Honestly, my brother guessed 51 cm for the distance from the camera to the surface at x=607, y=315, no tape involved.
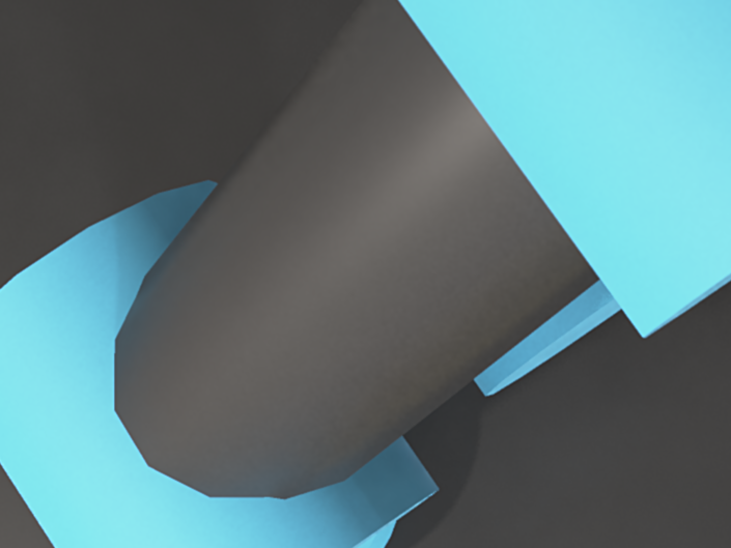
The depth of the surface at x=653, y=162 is 17.3 cm.
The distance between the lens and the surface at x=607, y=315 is 39.8 cm.
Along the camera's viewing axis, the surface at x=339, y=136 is 22.1 cm out.
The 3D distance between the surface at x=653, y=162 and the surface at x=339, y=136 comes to 6.1 cm.
